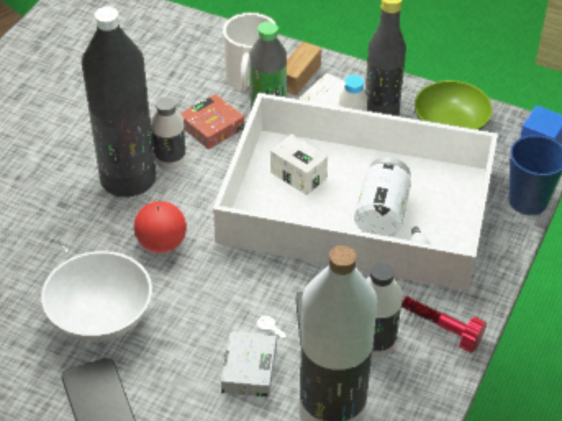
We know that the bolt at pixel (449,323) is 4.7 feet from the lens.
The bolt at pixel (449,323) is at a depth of 4.7 feet.
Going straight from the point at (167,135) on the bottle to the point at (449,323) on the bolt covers 1.6 feet.
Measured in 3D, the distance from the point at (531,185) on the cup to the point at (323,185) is 0.9 feet.
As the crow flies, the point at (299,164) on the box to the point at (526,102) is 4 feet.
